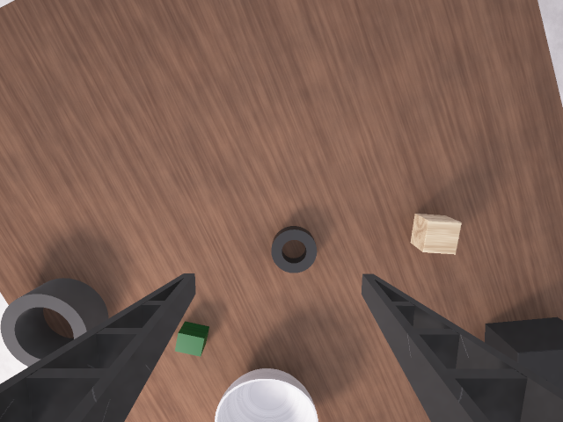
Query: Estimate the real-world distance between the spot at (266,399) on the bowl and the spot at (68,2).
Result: 23 in.
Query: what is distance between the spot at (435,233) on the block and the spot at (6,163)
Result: 21.7 in.
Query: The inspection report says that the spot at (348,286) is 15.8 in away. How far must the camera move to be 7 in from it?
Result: 8.8 in.
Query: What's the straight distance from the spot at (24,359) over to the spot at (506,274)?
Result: 23.9 in.
